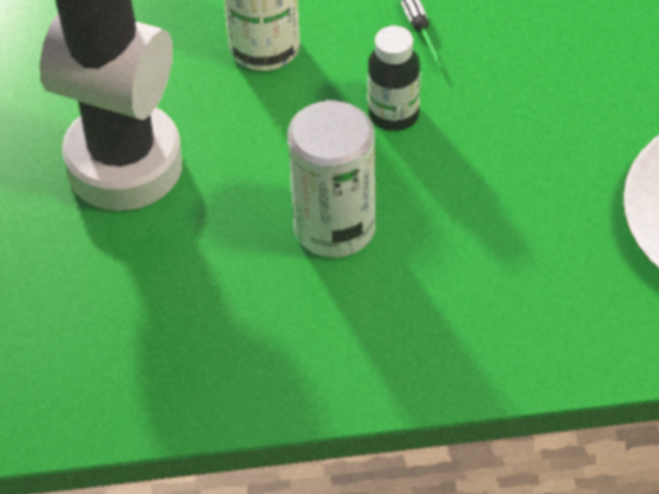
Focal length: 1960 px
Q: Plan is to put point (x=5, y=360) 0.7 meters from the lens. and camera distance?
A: The range from the camera to point (x=5, y=360) is 1.5 meters.
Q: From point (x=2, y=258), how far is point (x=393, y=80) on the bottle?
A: The 3D distance between point (x=393, y=80) on the bottle and point (x=2, y=258) comes to 0.3 meters.
